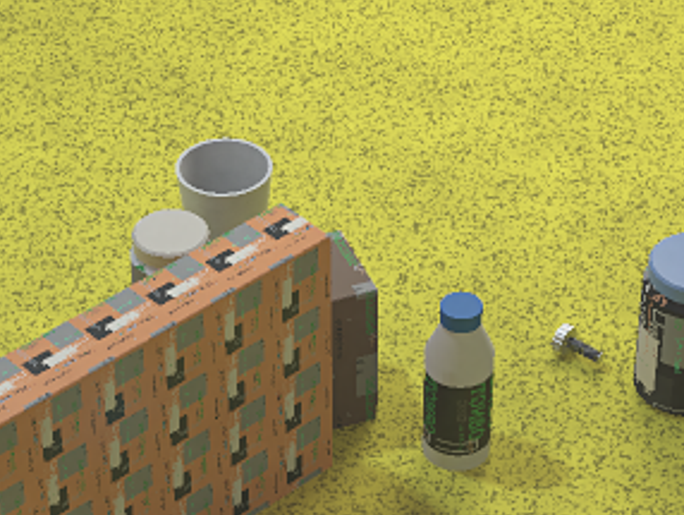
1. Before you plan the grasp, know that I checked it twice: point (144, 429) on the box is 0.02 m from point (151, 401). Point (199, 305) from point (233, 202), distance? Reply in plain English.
A string stretched from point (199, 305) to point (233, 202) would measure 0.26 m.
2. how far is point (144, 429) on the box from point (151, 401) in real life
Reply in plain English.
Between point (144, 429) on the box and point (151, 401), the distance is 0.02 m.
